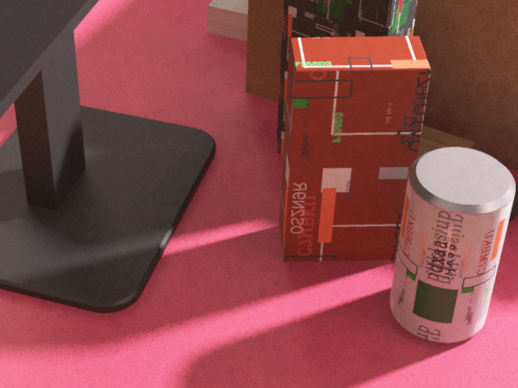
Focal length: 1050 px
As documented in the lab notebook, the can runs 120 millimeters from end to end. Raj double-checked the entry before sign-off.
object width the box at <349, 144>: 82 millimeters
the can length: 120 millimeters
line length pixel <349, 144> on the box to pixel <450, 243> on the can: 90 millimeters
